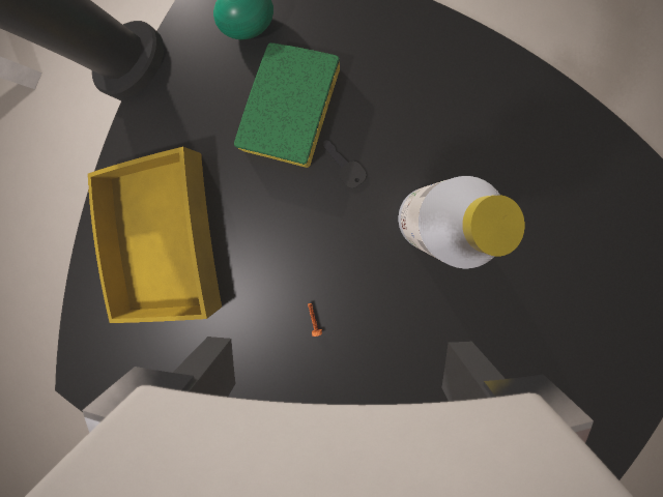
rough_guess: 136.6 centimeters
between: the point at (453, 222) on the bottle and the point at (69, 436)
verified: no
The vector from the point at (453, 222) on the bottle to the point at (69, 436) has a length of 179.2 centimeters.
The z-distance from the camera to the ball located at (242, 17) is 24.4 centimeters.
